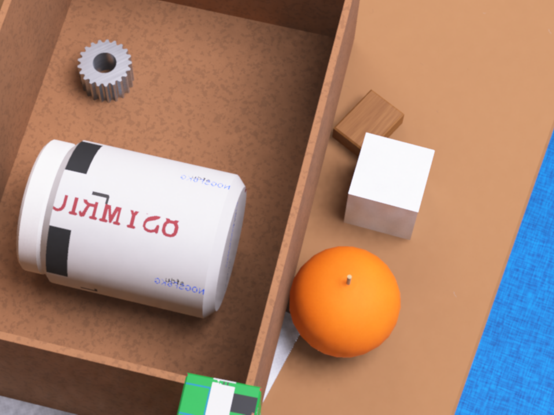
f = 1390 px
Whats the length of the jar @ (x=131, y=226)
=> It measures roughly 0.132 meters.
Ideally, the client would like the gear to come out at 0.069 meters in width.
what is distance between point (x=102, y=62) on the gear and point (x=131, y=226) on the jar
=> That's roughly 0.172 meters.
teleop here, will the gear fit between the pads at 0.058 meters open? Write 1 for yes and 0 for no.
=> 1
